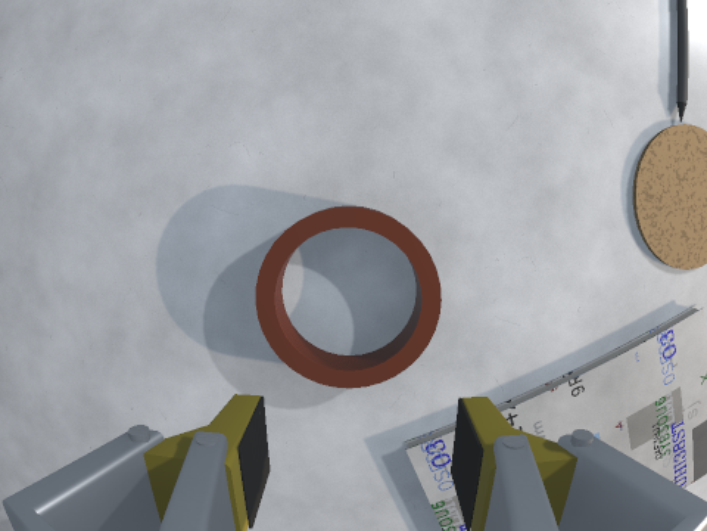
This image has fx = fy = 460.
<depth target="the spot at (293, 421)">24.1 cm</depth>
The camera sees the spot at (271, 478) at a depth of 24.8 cm.
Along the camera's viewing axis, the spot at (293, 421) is 24.1 cm out.
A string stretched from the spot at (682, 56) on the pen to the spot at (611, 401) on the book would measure 20.6 cm.
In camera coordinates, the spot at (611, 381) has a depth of 22.6 cm.
